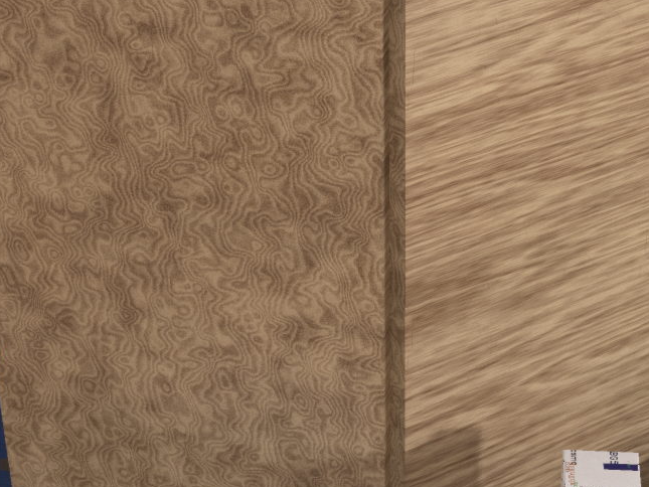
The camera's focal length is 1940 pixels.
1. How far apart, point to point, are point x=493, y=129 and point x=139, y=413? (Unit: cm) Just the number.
26.6
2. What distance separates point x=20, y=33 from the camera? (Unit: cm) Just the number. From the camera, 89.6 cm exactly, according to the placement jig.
89.6
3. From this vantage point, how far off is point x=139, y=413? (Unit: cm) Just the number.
100.2
